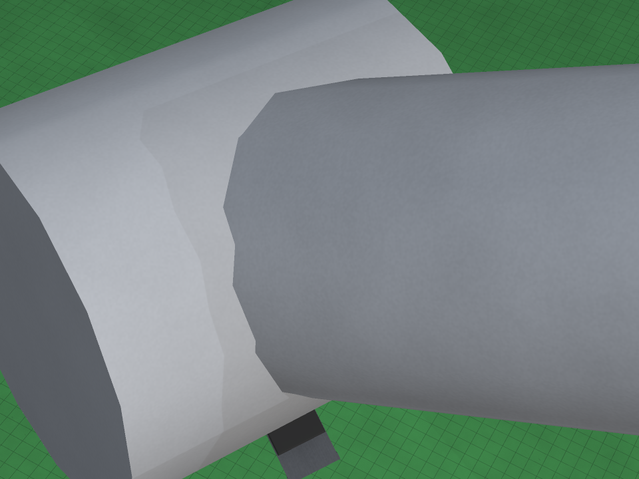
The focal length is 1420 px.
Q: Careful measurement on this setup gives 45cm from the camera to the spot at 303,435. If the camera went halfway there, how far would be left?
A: 22.5cm
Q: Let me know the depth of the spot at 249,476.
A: About 134.2cm
